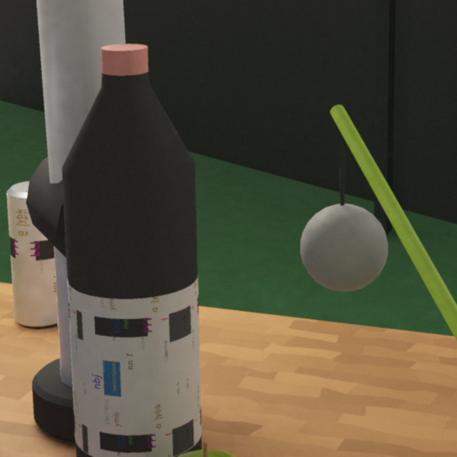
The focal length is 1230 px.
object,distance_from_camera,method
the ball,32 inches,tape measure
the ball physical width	2.3 inches
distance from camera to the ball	32 inches
